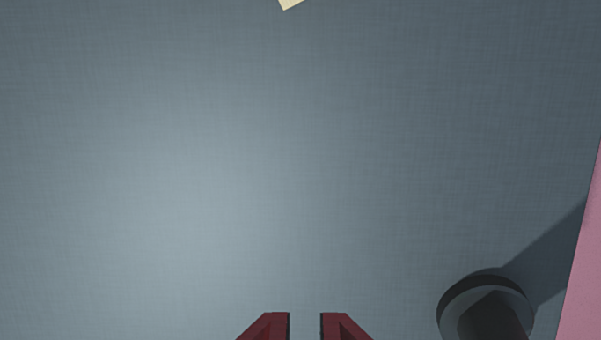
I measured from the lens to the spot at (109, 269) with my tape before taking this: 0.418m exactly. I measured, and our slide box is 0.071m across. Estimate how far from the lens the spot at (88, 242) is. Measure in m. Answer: approx. 0.409m
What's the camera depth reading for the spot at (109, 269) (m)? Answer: 0.418m
